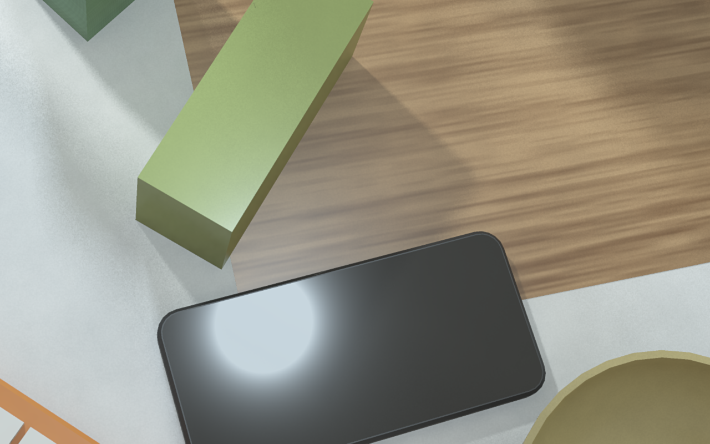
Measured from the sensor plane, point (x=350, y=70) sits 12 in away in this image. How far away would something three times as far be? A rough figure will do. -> 36 in
